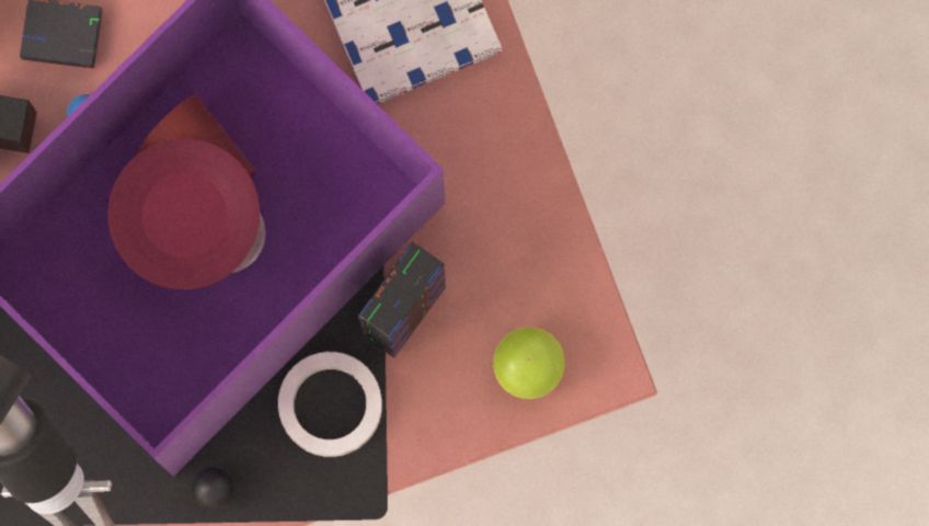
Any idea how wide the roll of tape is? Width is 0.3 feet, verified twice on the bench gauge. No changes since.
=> The true width of the roll of tape is 0.3 feet.
